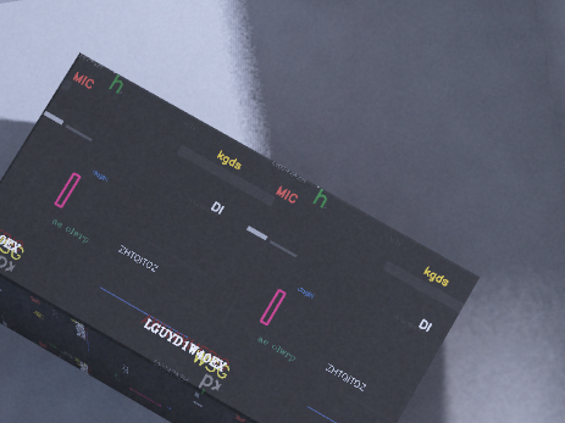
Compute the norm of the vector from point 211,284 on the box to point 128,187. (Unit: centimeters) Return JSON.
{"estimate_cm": 3.4}
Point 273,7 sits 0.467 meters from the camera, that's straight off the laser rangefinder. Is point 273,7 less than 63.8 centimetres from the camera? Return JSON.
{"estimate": true}
